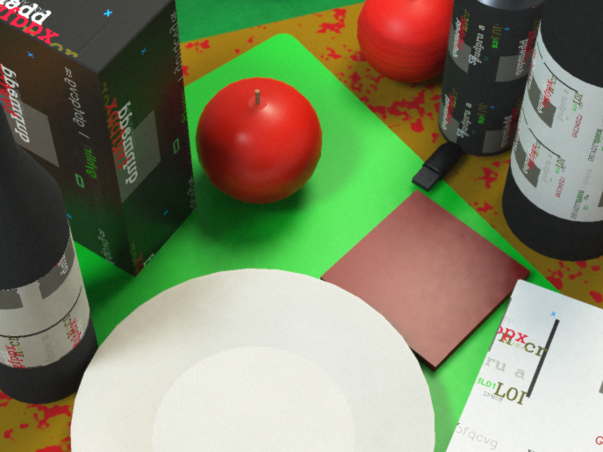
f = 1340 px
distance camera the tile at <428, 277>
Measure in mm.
Depth: 751 mm.
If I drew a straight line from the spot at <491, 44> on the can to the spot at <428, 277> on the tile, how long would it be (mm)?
Around 134 mm, point to point.
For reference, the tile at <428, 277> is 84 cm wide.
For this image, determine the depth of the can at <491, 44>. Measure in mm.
Somewhere near 725 mm.
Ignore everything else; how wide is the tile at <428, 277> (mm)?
I think there's been a mix-up: it looks like 84 mm, not 84 cm.
